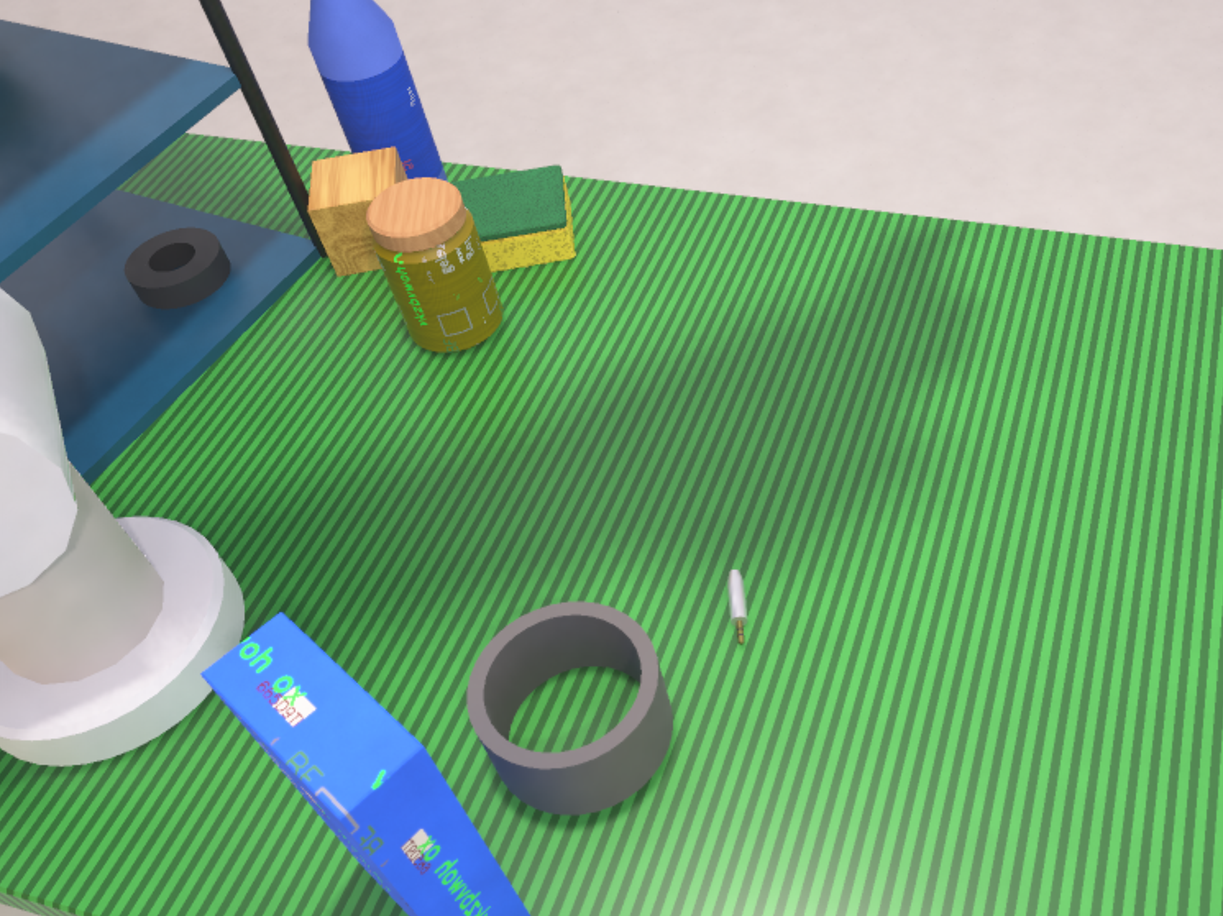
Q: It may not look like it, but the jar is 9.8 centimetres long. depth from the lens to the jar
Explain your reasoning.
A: True size: about 9.8 cm (from the question)
Opposite edges: (406, 182), (462, 350)
Apparent size = sqrt((462 - 406)^2 + (350 - 182)^2) = 177 px
Focal length: about 1220 px
Distance = focal length * true size / apparent size = 1220 * 9.8 / 177 = 67.5 cm
